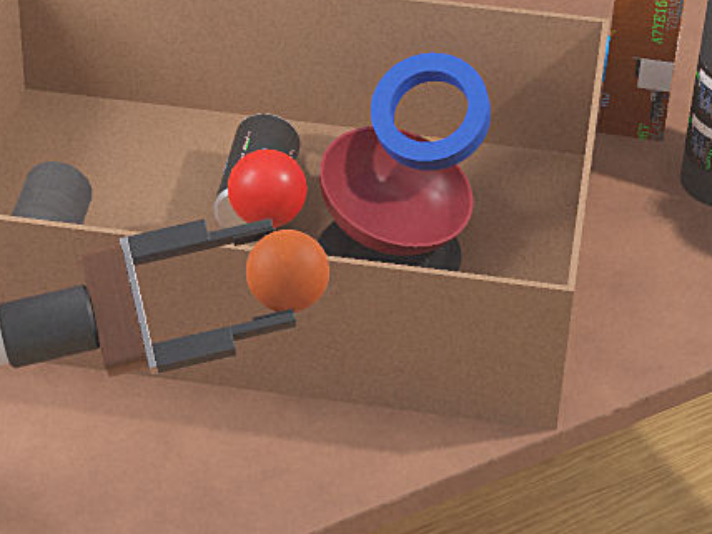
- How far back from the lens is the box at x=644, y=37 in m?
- 2.45 m
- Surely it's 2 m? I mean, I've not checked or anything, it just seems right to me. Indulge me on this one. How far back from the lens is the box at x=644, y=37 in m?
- 2.45 m
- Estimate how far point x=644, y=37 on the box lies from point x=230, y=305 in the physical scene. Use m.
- 0.55 m
